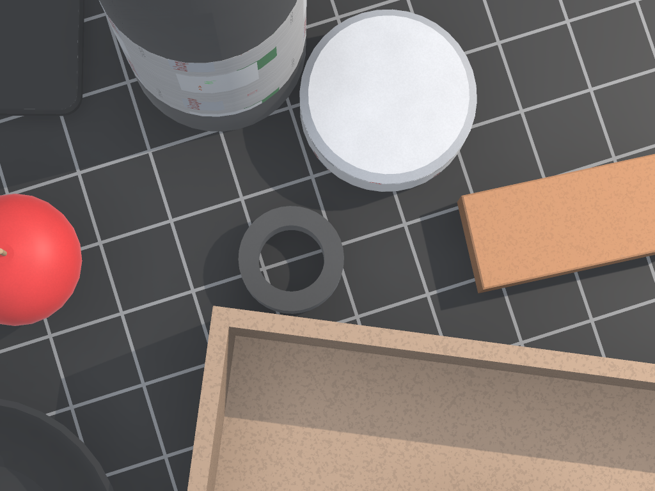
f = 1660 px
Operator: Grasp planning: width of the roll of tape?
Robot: about 51 millimetres
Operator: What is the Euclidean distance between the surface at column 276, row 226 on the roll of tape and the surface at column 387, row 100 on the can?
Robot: about 80 millimetres
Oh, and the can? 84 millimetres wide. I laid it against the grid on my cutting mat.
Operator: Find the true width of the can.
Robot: 84 millimetres
